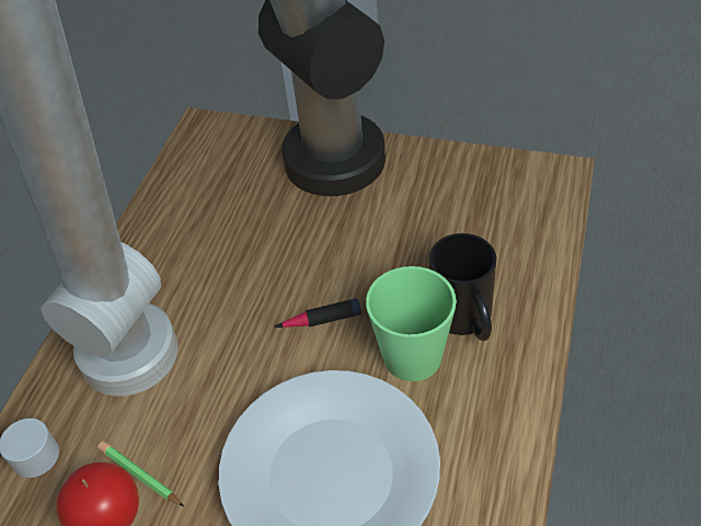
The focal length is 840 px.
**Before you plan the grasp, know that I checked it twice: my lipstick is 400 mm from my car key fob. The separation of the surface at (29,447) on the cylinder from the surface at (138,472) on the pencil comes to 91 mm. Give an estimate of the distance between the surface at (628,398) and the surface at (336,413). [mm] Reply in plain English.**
I get 936 mm.

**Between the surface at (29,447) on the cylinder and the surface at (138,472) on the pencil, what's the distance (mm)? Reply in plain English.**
No need to estimate: it's 91 mm.

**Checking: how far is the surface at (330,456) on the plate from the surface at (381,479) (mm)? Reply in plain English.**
47 mm

